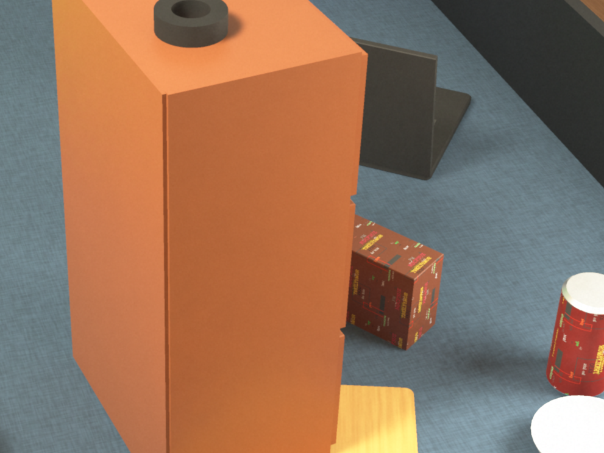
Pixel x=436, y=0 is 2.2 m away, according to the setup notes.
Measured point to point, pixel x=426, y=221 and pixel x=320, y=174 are 0.6 m apart.
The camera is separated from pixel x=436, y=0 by 2.2 m.
